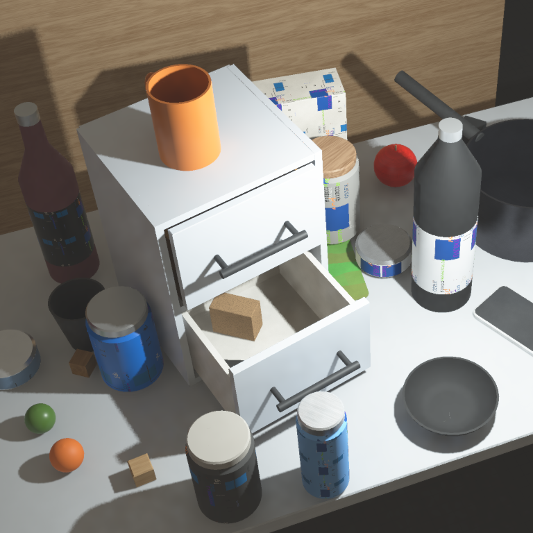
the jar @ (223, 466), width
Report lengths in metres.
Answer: The span of the jar @ (223, 466) from edge to edge is 0.08 m.
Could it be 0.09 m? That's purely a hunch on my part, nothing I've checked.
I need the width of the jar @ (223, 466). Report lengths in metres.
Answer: For the jar @ (223, 466), the width is 0.08 m.
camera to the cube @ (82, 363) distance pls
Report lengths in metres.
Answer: The cube @ (82, 363) has a depth from the camera of 1.47 m.
